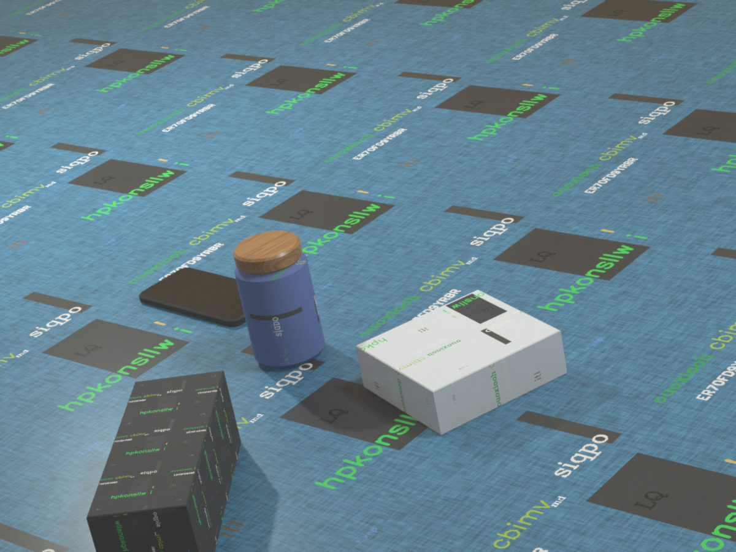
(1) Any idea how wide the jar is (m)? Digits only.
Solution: 0.06
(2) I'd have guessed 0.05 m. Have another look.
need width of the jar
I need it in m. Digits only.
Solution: 0.06
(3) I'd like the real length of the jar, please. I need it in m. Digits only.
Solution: 0.12
